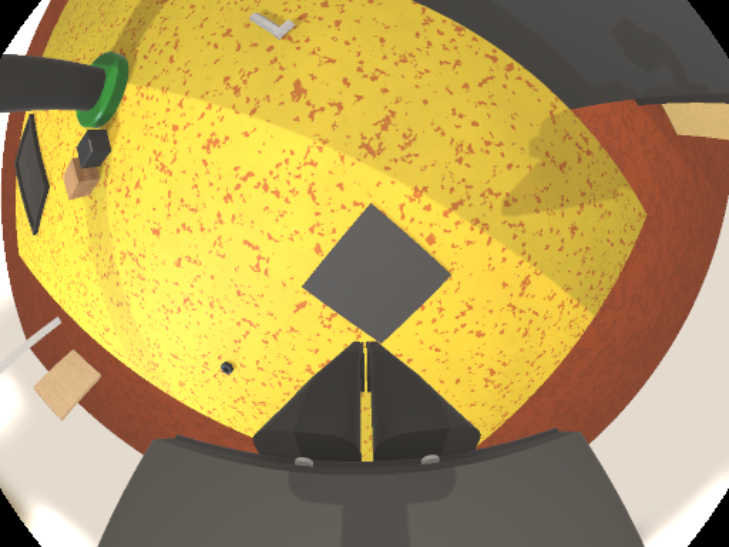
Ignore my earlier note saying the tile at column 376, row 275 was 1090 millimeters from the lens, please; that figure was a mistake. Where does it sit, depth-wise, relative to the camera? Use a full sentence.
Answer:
The tile at column 376, row 275 sits 216 millimeters from the camera.
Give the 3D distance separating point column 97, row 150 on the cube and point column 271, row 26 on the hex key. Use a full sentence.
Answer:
The straight-line distance between point column 97, row 150 on the cube and point column 271, row 26 on the hex key is 210 millimeters.
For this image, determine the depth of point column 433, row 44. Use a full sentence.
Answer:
Measured from the camera, point column 433, row 44 is 147 millimeters away.
